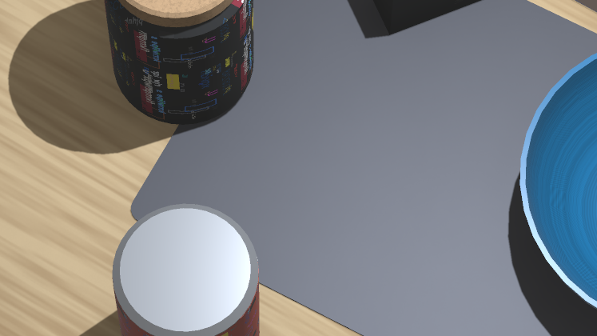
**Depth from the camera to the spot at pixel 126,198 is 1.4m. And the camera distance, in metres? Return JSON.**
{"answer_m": 1.4}

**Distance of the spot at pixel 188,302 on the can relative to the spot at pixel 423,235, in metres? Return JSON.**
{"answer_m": 0.18}

